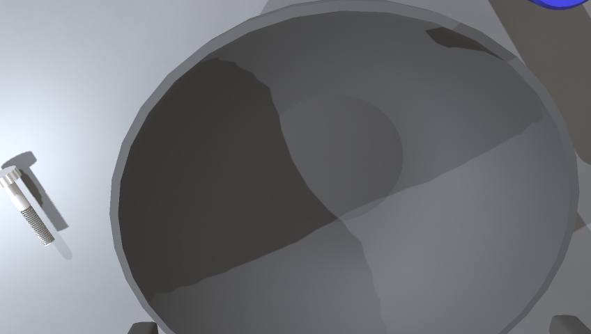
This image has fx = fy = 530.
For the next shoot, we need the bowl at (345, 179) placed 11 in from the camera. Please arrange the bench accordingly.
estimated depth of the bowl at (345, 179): 10 in
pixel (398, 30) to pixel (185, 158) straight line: 4 in
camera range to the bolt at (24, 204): 10 in
